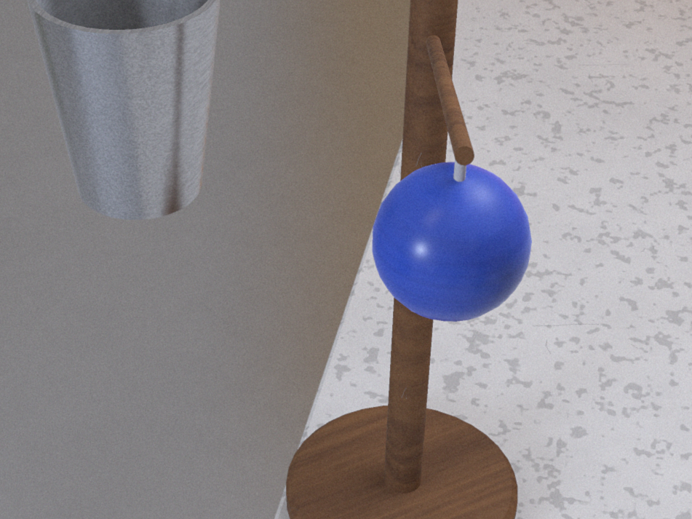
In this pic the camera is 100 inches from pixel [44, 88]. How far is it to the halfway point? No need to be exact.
50 inches.

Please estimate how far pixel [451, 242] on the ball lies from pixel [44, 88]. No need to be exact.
86 inches.

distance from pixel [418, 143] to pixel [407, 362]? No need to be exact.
5 inches.

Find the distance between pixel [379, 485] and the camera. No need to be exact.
30 inches.

